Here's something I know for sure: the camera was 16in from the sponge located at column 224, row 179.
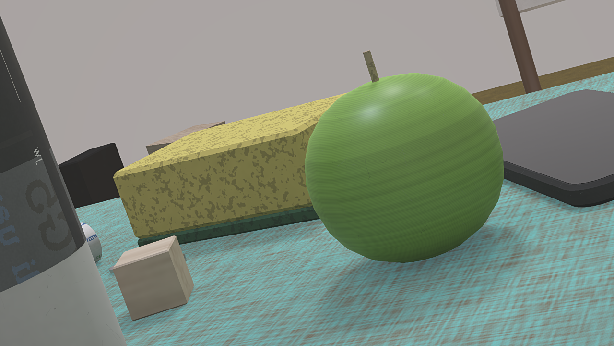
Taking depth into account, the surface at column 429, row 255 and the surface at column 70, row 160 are 98in apart.
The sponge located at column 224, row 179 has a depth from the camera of 16in.
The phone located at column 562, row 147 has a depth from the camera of 14in.
